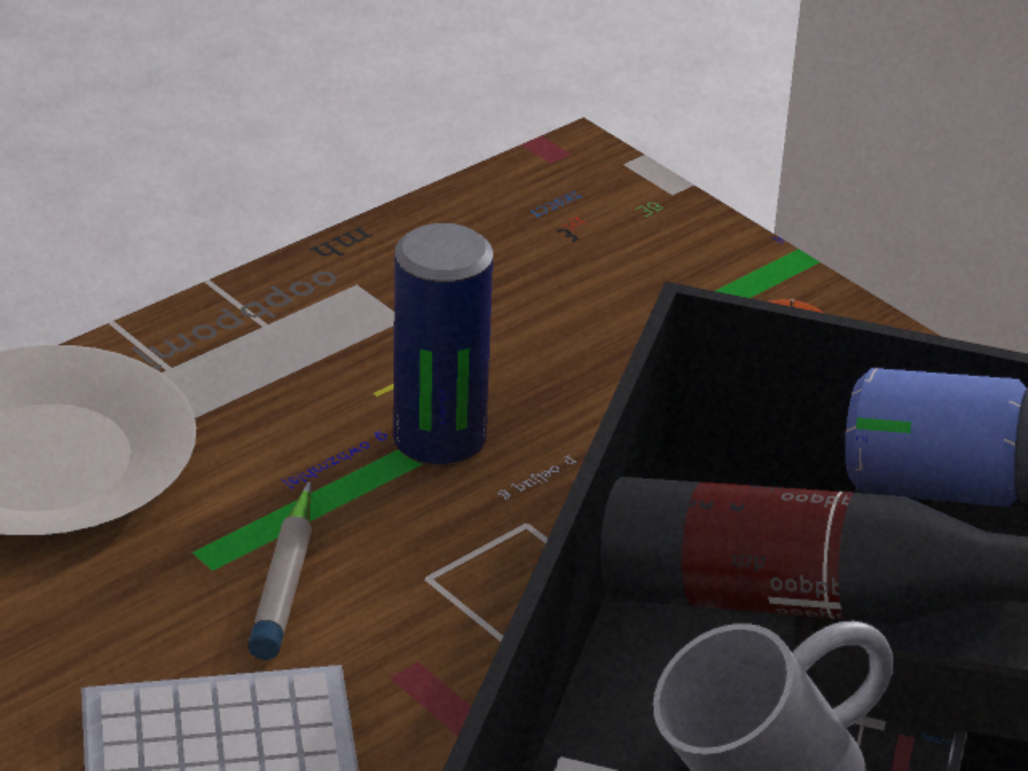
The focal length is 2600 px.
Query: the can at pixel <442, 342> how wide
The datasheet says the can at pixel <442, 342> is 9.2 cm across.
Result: 9.2 cm
